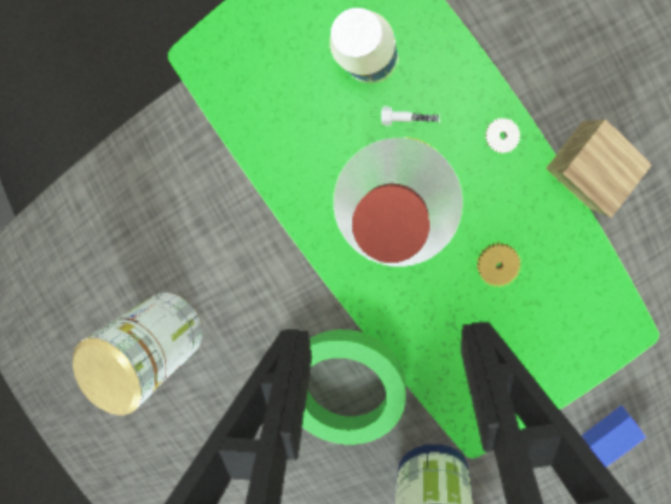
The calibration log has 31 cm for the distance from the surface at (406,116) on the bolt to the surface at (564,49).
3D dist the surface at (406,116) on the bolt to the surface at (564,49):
31 cm
